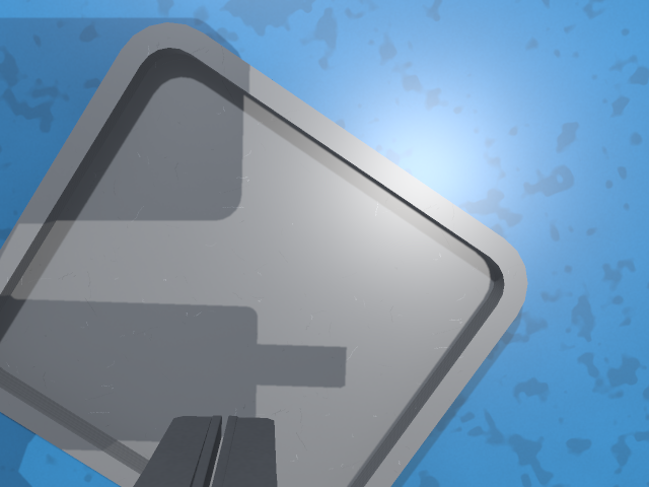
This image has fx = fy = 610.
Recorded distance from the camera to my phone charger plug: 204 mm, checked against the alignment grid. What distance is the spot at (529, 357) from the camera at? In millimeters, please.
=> 190
